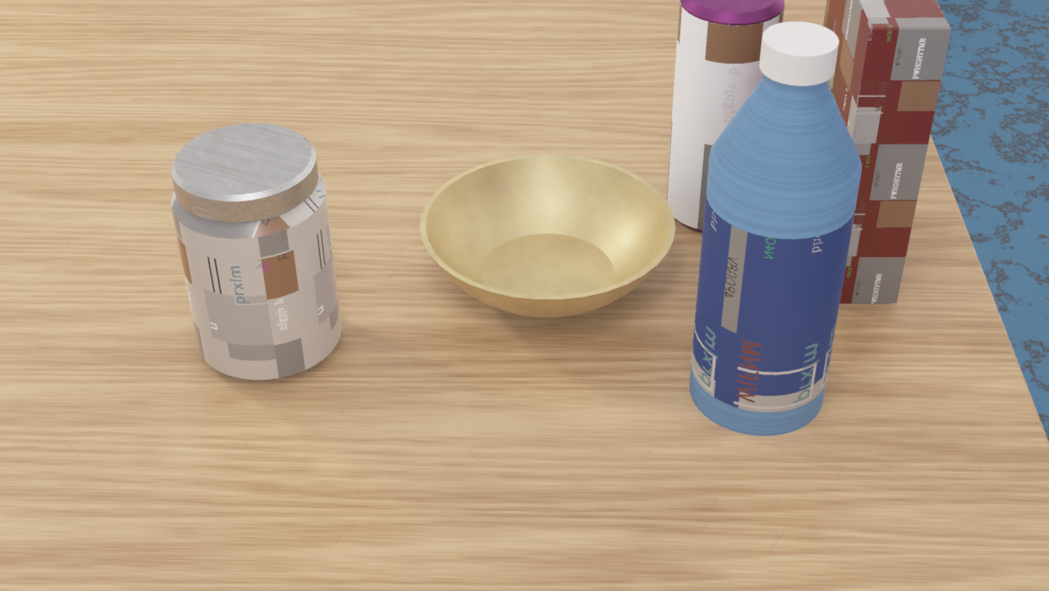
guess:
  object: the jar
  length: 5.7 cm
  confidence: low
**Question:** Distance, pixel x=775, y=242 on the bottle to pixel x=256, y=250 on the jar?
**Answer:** Looks like 22.8 cm.

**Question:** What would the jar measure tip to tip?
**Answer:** It's about 12.2 cm long.

